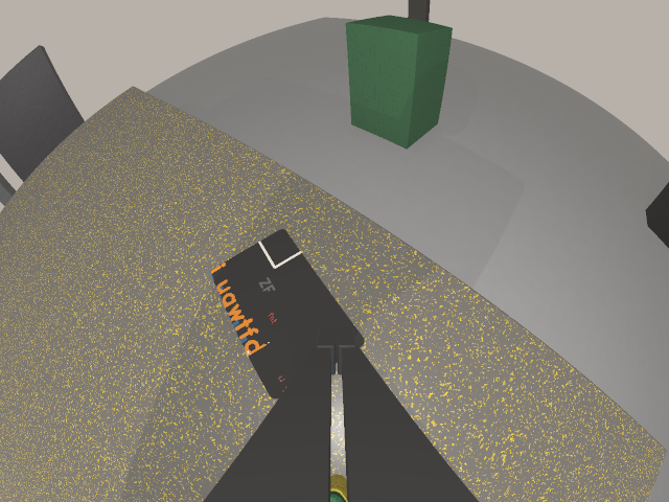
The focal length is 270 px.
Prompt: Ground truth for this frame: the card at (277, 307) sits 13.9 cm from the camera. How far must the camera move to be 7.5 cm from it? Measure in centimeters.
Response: 6.4 cm

